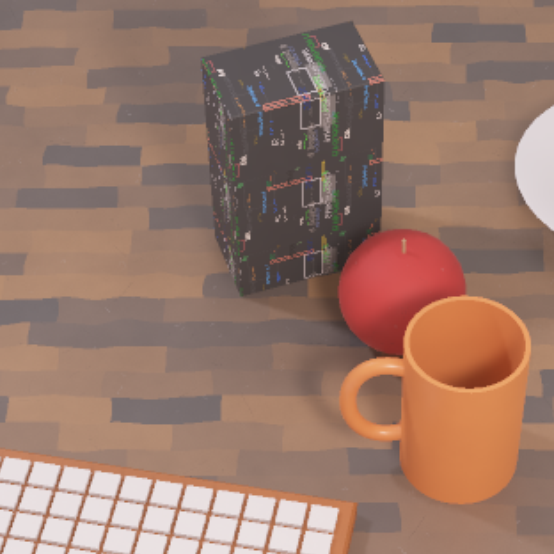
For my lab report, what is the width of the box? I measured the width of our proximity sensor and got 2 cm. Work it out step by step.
Depth ≈ 116.8 cm
Opposite edges: (211, 165), (382, 151)
Size in the image = √((382 − 211)² + (165 − 151)²) = 172 px
Focal length ≈ 1860 px
Actual size = depth × size in the image / focal length = 116.8 × 172 / 1860 = 10.8 cm
